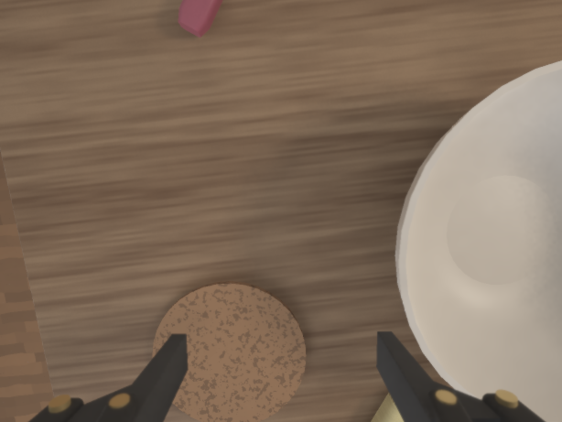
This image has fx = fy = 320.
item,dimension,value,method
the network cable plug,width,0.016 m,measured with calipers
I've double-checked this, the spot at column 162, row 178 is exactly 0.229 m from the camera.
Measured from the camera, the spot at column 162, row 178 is 0.229 m away.
